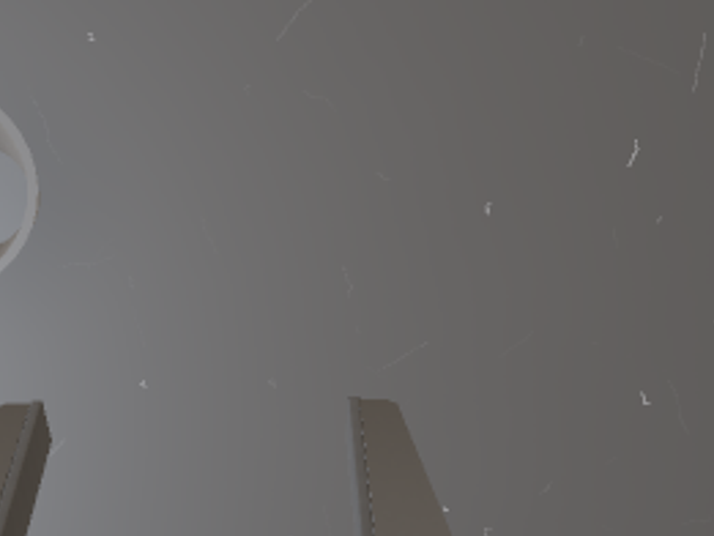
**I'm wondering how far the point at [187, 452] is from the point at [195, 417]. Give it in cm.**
1.5 cm.

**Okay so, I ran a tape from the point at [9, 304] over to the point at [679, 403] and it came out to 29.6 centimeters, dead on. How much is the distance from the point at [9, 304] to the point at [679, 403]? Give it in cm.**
29.6 cm.

